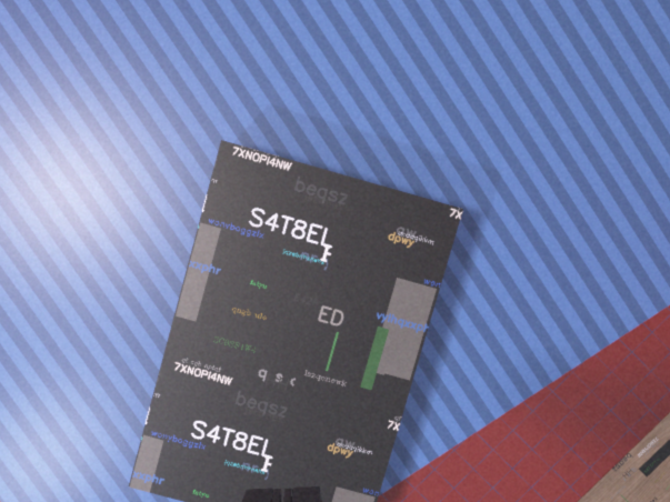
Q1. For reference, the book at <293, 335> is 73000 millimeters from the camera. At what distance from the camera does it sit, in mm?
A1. That 73000 millimeters doesn't fit this picture. I'd estimate 330 millimeters.

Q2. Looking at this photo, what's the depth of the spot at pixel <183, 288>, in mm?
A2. 327 millimeters.

